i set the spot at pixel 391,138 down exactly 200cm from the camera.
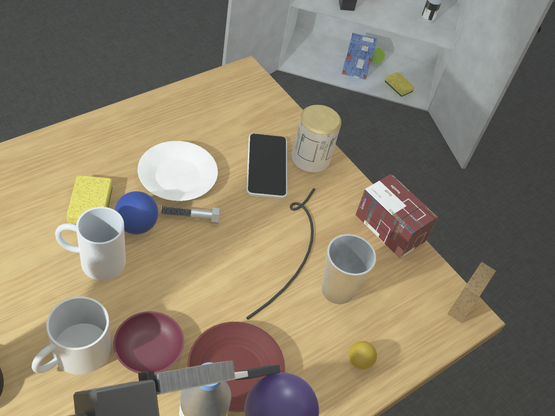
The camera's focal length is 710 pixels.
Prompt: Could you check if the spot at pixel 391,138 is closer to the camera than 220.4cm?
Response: yes

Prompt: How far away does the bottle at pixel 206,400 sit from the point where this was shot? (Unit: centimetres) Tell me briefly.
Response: The depth is 65.3cm.

